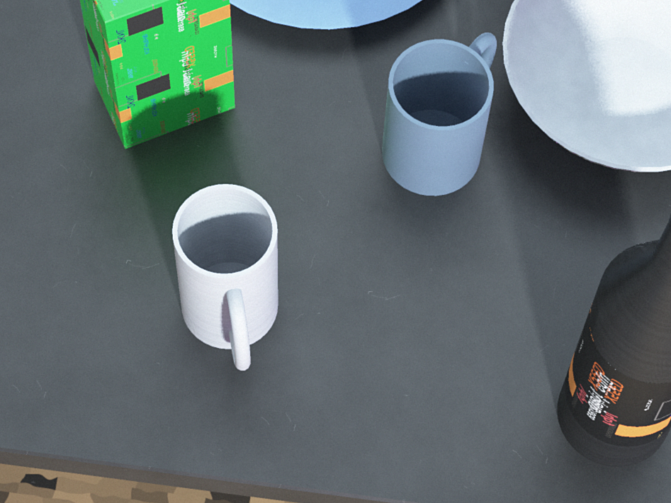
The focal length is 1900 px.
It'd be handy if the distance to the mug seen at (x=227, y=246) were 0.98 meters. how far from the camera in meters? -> 1.28 meters
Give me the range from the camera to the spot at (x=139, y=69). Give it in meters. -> 1.26 meters
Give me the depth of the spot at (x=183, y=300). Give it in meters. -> 1.26 meters
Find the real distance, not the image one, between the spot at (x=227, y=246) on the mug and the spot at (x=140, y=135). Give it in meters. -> 0.12 meters
